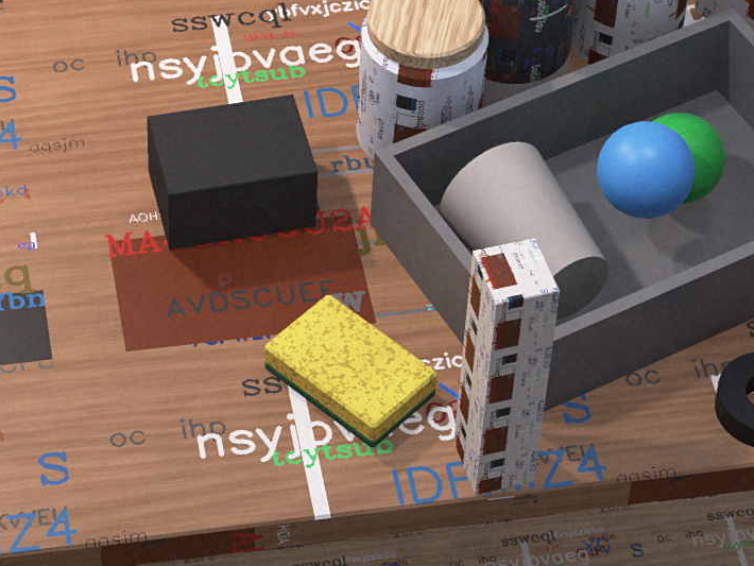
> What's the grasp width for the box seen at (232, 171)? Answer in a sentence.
I'd say 11 cm.
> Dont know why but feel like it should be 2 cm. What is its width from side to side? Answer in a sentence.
It's about 11 cm across.
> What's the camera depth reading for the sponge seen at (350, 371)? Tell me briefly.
Maybe 193 cm.
